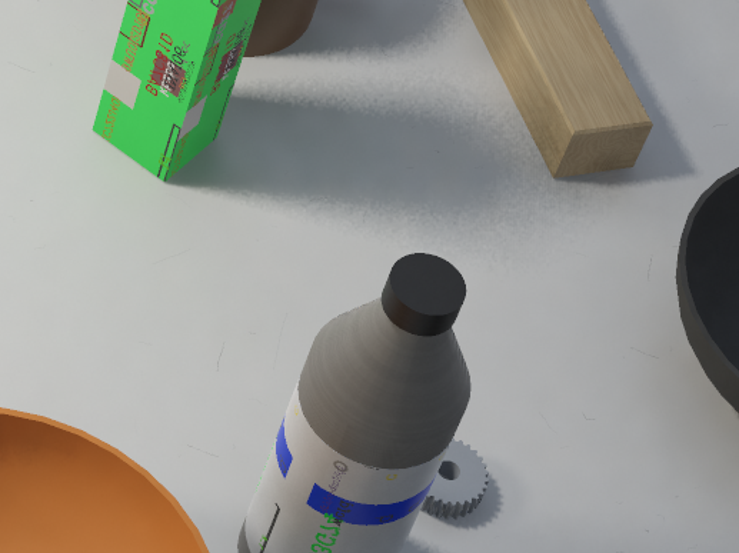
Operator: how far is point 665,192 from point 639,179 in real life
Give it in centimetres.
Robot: 1.4 cm
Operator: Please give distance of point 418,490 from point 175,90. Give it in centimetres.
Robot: 24.7 cm
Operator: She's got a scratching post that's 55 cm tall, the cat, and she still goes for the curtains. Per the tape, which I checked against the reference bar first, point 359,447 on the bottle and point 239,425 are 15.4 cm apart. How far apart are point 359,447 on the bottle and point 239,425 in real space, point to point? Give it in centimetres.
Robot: 15.4 cm
